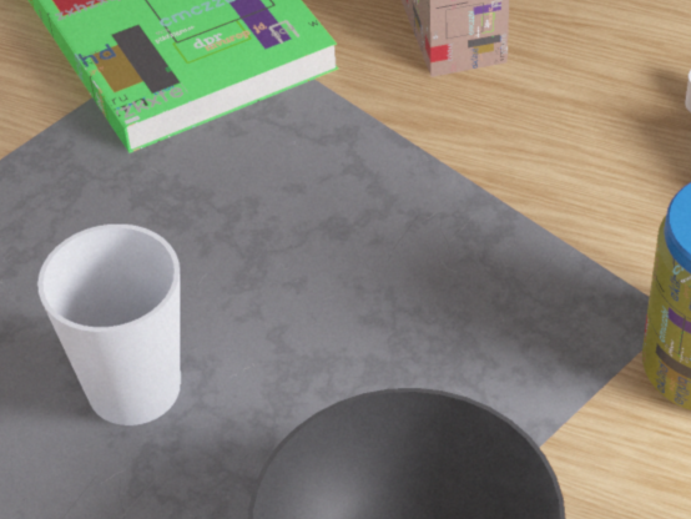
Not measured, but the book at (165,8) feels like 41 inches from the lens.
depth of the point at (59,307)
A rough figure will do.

42 inches

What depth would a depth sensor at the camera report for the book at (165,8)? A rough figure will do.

53 inches

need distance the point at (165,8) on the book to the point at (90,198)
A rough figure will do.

7 inches

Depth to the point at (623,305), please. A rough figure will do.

46 inches

